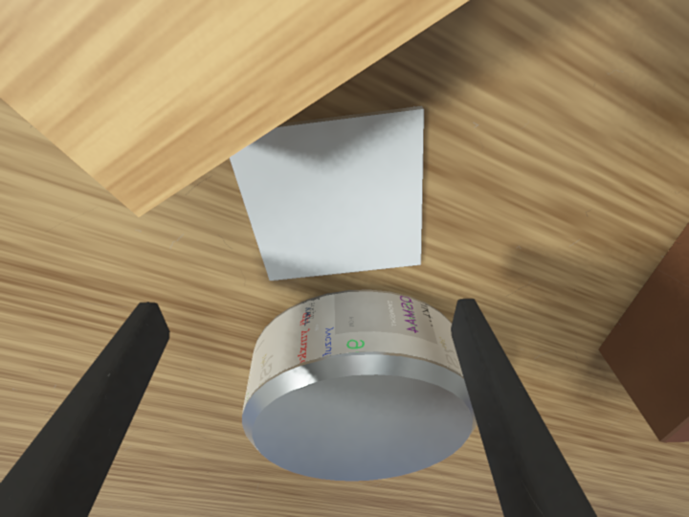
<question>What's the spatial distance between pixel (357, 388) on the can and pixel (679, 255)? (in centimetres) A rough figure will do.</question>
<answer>~11 centimetres</answer>
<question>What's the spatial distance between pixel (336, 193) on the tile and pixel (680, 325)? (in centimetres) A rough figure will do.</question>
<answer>~12 centimetres</answer>
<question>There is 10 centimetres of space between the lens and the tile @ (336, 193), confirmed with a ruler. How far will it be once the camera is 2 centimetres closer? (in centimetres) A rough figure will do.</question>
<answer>8 centimetres</answer>
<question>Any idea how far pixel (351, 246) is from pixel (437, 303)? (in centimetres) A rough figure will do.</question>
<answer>~4 centimetres</answer>
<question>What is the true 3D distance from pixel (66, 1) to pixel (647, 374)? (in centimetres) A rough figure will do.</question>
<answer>~17 centimetres</answer>
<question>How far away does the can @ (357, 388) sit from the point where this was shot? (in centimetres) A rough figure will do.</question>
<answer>~10 centimetres</answer>
